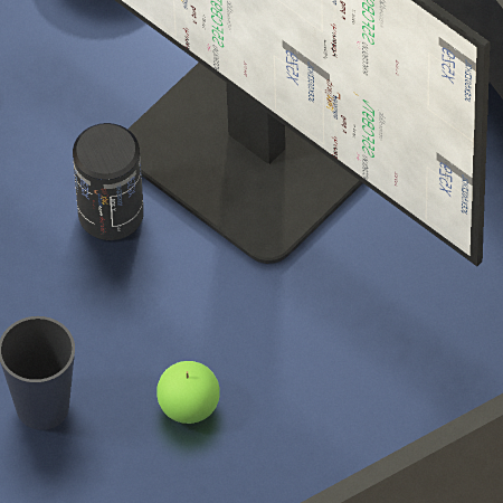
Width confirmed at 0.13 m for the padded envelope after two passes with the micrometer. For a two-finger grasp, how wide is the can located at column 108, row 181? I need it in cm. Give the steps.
Distance from the camera ≈ 527.1 cm
Edge pixels: (74, 184), (141, 179)
Span in the image = sqrt((141 - 74)^2 + (184 - 179)^2) = 67 px
Focal length ≈ 5350 px
True span = distance from the camera * span in the image / focal length = 527.1 * 67 / 5350 = 6.6 cm
